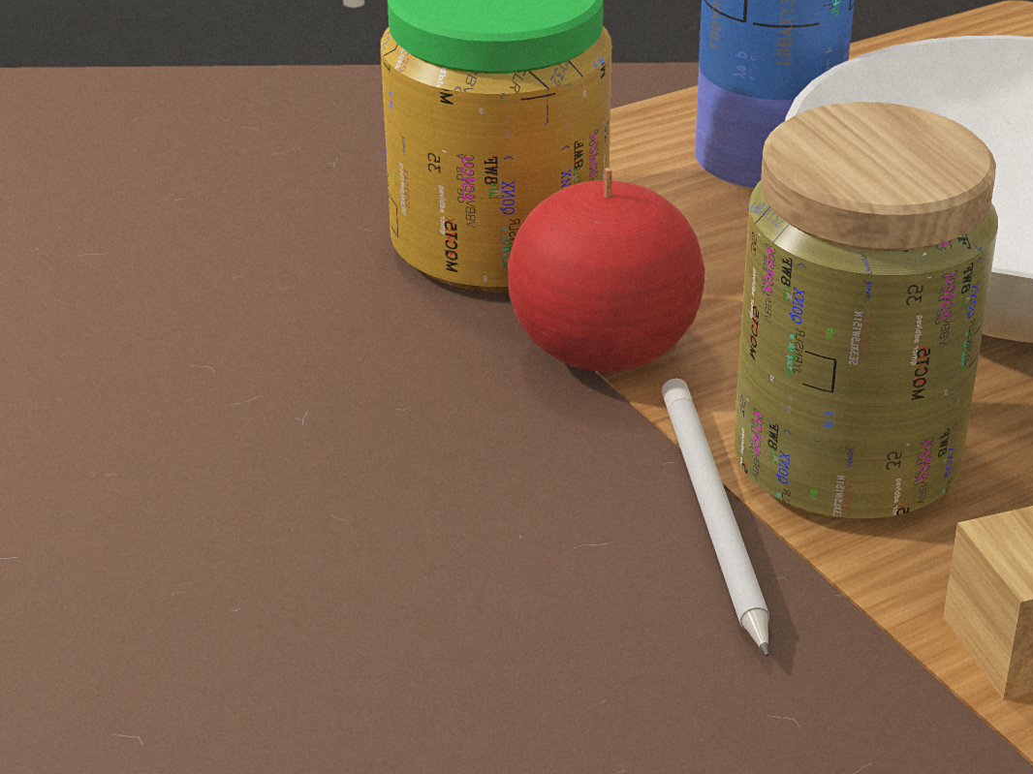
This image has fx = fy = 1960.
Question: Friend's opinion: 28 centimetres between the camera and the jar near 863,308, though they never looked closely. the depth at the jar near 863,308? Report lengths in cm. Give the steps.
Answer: Actual size ≈ 7.2 cm
Edges: (742, 302), (984, 321)
Apparent size = √((984 - 742)² + (321 - 302)²) = 243 px
Depth = focal length · actual size / apparent size = 1960 · 7.2 / 243 = 58.1 cm
